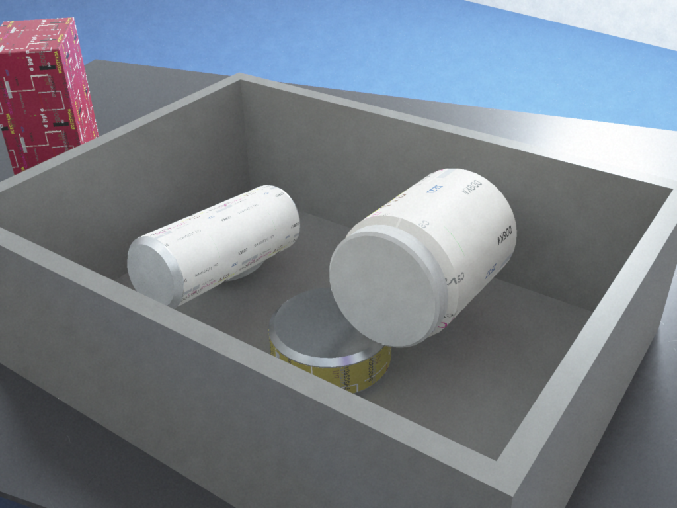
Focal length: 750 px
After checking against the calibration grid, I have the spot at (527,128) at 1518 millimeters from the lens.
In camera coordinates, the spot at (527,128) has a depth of 1518 millimeters.
